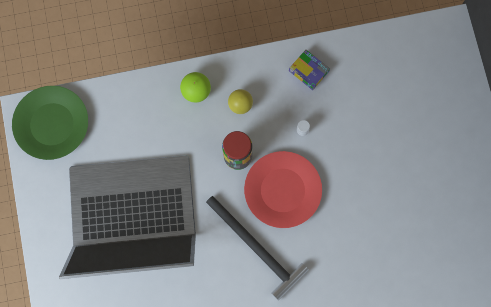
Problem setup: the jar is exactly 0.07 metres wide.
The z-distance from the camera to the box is 2.07 metres.
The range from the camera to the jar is 1.92 metres.
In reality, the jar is 0.07 metres wide.
